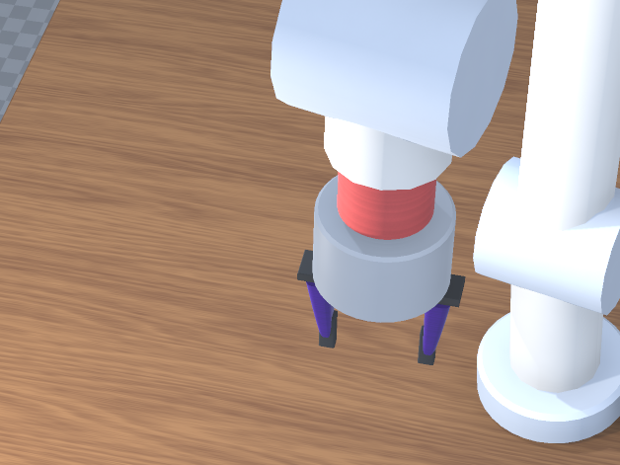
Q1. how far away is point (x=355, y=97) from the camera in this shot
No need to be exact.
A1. about 117 centimetres

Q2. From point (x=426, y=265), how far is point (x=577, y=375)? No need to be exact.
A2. about 52 centimetres

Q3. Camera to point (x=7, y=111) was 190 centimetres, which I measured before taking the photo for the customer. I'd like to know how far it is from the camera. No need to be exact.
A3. 190 centimetres

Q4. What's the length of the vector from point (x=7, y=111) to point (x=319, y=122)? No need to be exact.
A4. about 26 centimetres

